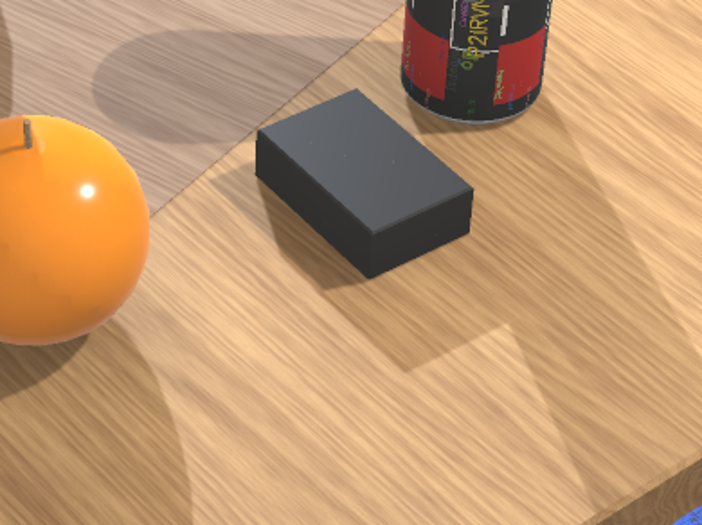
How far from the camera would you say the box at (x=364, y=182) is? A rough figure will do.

It's roughly 0.85 metres from the lens.

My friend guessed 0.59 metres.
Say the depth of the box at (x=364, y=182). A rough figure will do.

0.85 metres or so.

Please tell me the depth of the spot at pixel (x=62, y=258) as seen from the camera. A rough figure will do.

It's roughly 0.77 metres from the lens.

